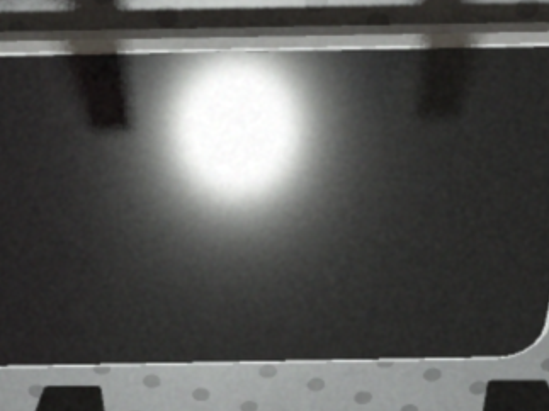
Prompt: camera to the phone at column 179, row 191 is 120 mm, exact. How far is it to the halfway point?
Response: Going by the figure you gave, it's 60 mm.

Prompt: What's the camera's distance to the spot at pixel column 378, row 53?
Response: The spot at pixel column 378, row 53 sits 110 mm from the camera.

